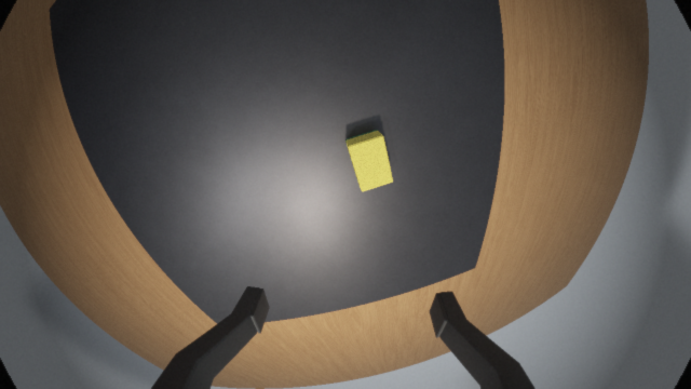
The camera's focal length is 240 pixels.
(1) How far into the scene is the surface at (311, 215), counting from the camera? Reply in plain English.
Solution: 486 mm or so.
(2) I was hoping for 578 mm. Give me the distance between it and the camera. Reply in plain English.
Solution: Roughly 486 mm.
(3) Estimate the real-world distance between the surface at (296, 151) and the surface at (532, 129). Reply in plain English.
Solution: roughly 1590 mm
